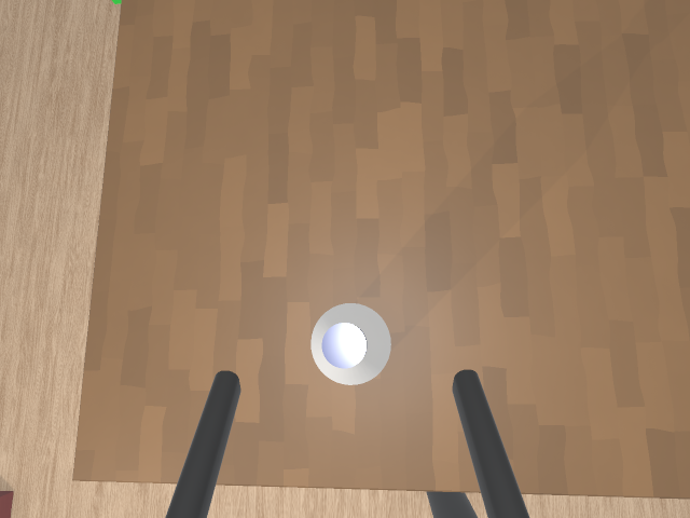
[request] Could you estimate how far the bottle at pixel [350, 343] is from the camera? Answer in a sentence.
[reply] The distance between the lens and the bottle at pixel [350, 343] is 11.2 inches.
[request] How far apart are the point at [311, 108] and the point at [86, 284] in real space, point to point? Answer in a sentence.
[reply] The straight-line distance between the point at [311, 108] and the point at [86, 284] is 44.3 inches.
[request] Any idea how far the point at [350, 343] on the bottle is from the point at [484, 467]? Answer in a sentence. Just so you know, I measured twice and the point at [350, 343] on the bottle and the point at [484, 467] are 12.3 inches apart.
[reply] The 3D distance between the point at [350, 343] on the bottle and the point at [484, 467] comes to 12.3 inches.
